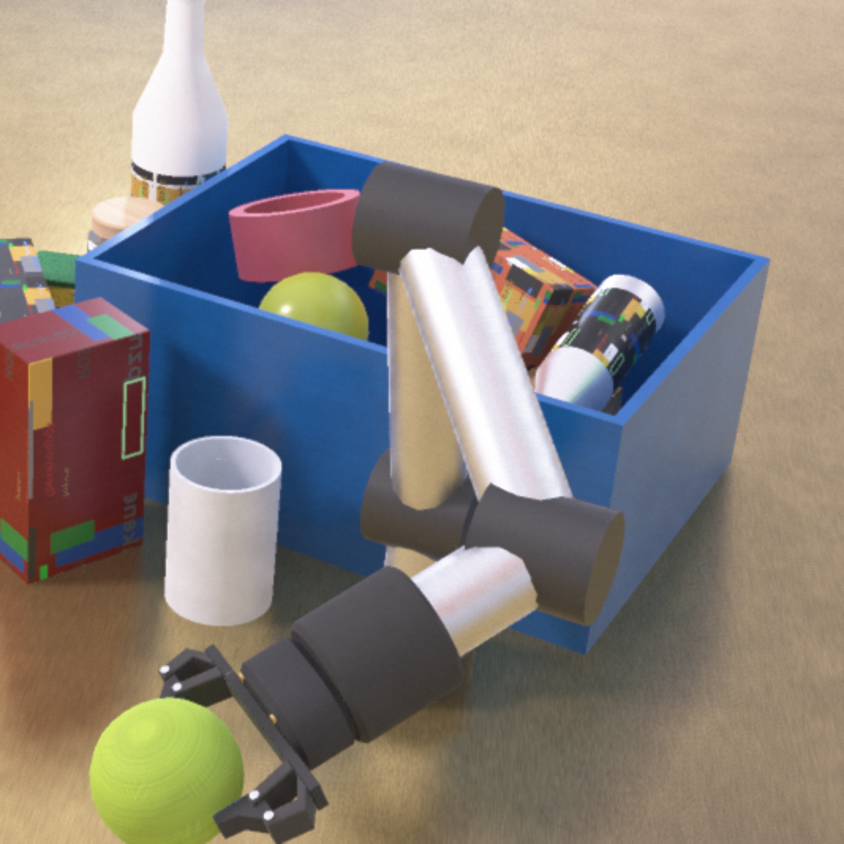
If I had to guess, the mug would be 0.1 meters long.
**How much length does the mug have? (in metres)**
approx. 0.12 meters

